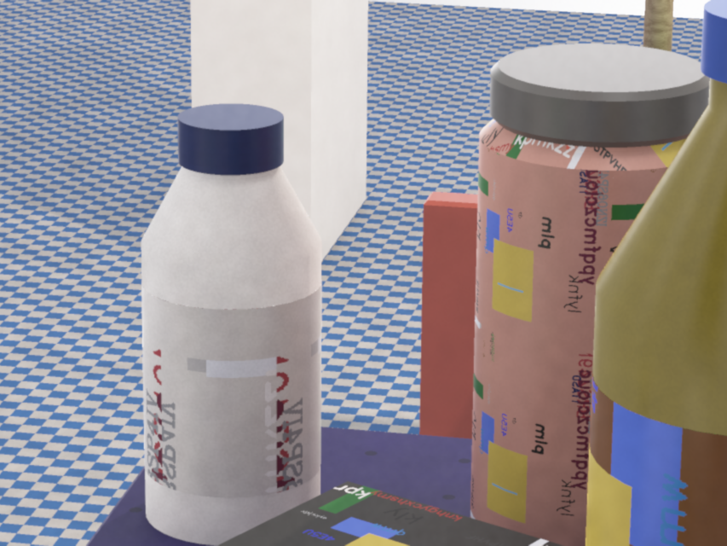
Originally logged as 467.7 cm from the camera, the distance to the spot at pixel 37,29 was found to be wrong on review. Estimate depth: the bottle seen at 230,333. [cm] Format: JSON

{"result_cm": 74.3}

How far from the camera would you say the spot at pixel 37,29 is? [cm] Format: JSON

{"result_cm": 499.6}

